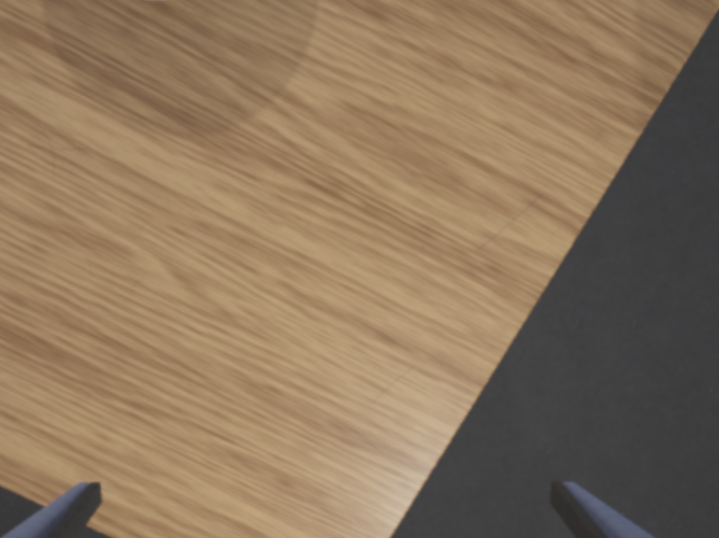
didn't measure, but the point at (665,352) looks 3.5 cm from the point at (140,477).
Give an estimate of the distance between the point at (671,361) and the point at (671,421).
13.1 cm.

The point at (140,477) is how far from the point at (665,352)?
111.2 cm.

